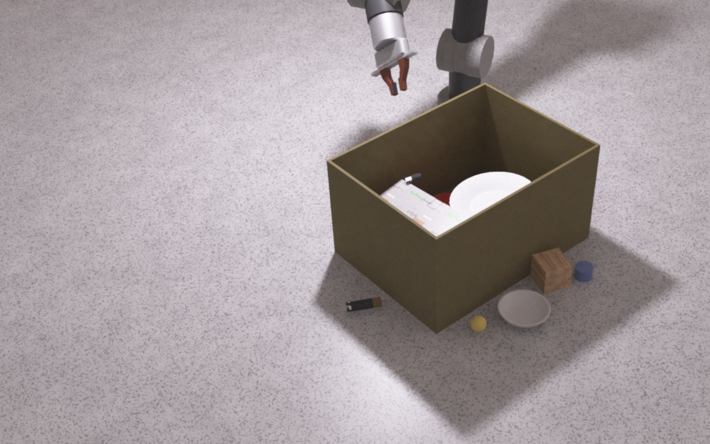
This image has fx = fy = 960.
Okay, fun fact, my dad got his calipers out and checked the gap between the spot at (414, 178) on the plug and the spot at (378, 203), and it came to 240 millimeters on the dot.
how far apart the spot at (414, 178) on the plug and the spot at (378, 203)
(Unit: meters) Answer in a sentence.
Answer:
The stated value is 0.24 m.
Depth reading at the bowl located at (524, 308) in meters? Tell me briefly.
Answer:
2.29 m from the camera.
